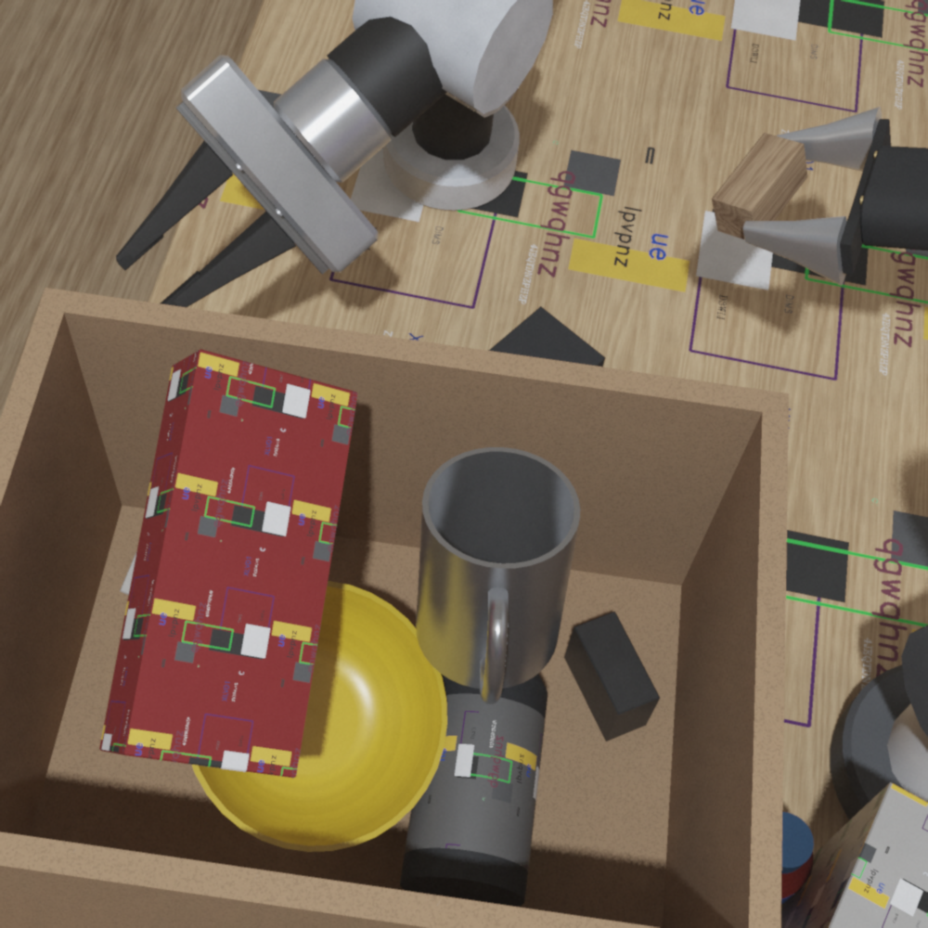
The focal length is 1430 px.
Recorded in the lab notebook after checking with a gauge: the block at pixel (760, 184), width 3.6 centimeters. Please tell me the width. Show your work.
Actual span = 3.6 cm (from the question)
No estimate is needed, so the answer is 3.6 cm.
